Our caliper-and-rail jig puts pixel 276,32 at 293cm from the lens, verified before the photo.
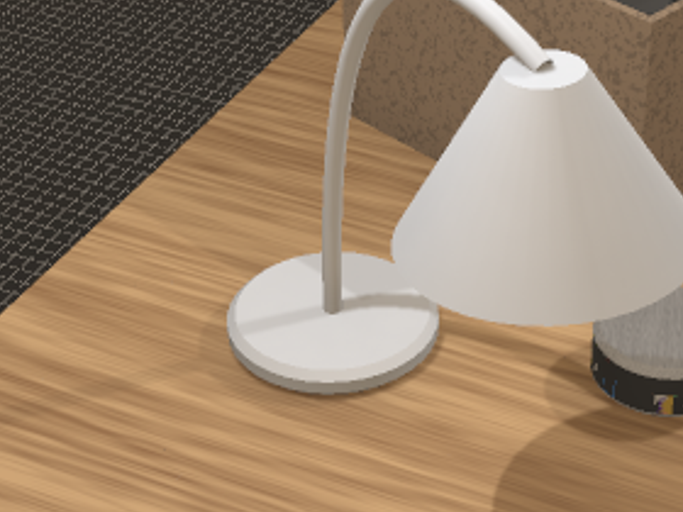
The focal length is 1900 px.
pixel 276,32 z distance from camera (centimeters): 293
